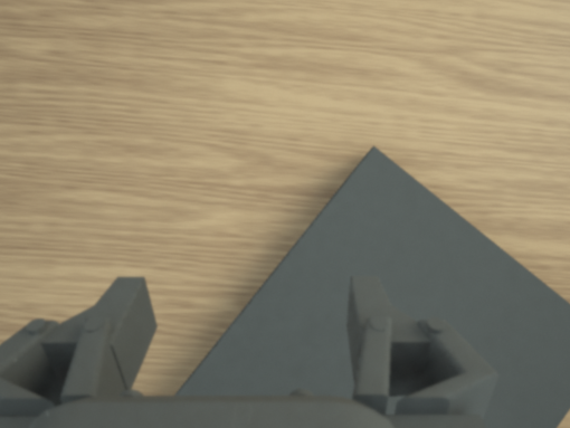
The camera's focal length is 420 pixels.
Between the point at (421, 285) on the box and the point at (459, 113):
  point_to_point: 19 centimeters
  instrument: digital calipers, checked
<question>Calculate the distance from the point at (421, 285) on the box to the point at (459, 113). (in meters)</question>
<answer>0.19 metres</answer>
